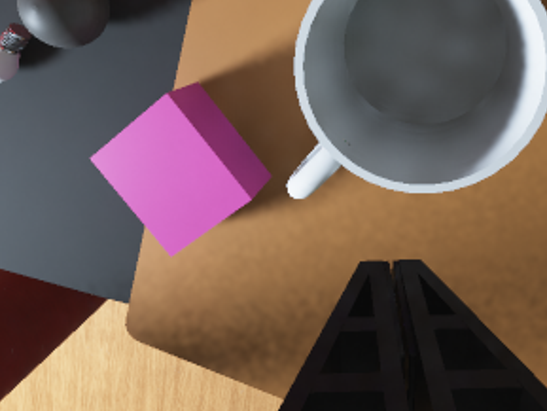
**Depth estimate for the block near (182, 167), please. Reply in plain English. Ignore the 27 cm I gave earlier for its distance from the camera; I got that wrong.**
The distance from the camera to the block near (182, 167) is 24.9 cm.

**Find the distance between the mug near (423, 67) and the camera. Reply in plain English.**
The mug near (423, 67) is at a depth of 22.2 cm.

